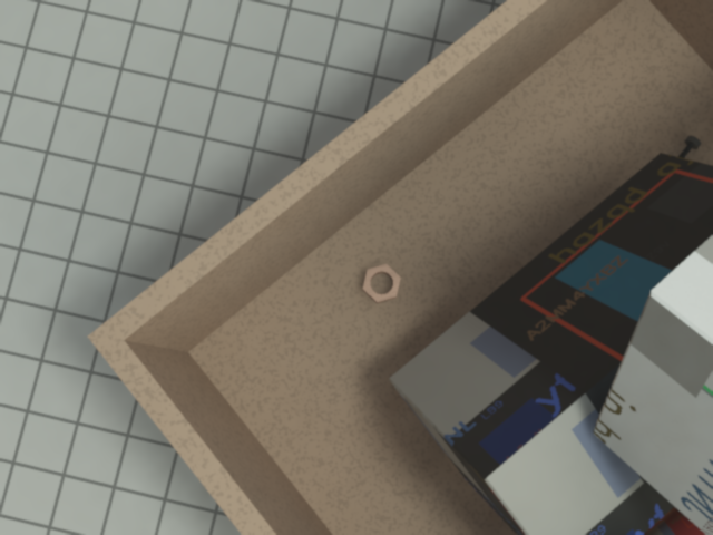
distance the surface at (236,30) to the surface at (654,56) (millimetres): 205
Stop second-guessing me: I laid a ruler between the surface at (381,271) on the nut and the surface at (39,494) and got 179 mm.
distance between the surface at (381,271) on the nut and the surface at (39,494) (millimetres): 179
